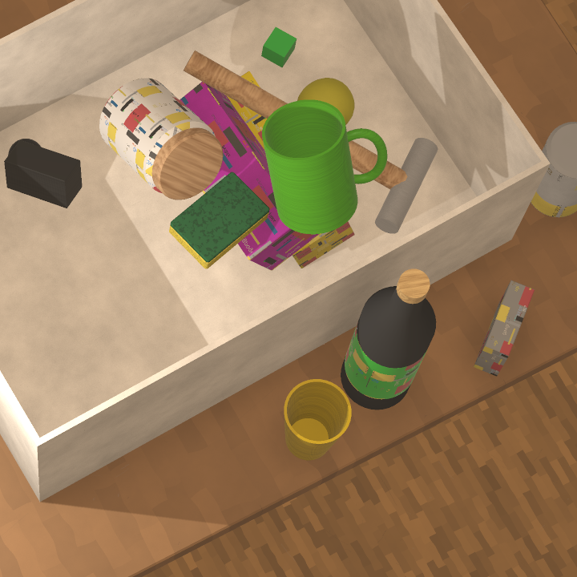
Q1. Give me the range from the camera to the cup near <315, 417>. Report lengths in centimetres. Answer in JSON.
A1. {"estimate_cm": 250}

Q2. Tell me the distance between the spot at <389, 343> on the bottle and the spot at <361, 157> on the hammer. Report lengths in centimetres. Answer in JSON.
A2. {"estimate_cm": 24}

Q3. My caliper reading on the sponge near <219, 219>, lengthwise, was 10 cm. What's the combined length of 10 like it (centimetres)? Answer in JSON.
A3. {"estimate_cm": 100}

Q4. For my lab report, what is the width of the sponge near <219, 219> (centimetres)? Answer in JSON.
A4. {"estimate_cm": 6}

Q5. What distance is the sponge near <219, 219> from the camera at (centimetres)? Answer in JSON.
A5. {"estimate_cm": 254}

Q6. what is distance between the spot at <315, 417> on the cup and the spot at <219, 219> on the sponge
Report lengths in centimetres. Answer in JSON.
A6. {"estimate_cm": 27}

